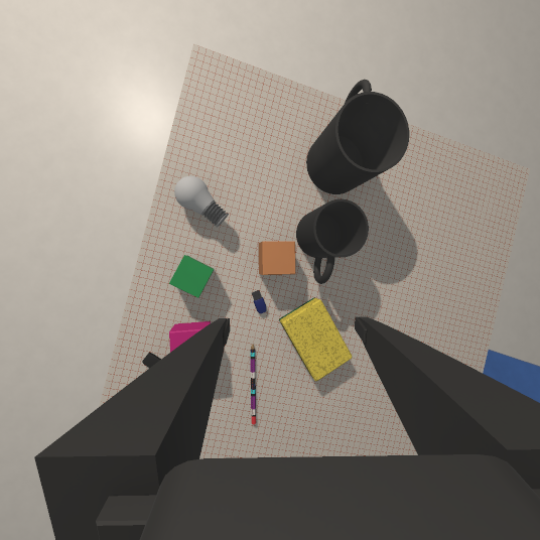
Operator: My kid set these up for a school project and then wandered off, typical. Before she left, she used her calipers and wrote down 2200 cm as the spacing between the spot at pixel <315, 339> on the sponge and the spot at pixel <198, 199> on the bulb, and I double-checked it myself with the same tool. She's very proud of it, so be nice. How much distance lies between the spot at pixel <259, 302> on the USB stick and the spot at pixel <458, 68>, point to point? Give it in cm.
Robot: Approx. 173.8 cm
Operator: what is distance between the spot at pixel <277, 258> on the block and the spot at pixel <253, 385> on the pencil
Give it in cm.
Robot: Approx. 18.9 cm
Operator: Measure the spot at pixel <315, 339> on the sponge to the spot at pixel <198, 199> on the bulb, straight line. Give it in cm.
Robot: That 2200 cm doesn't fit this picture. I'd estimate 24.8 cm.
